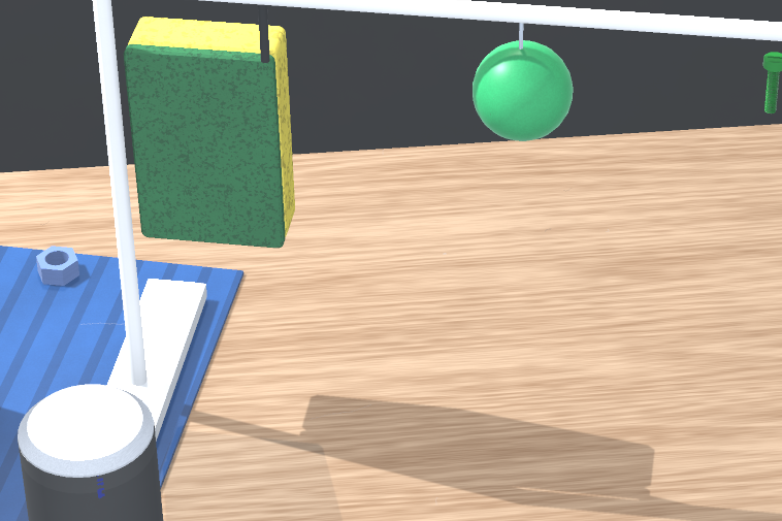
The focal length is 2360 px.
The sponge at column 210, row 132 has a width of 7 cm.
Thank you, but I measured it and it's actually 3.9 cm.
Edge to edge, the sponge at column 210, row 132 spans 3.9 cm.
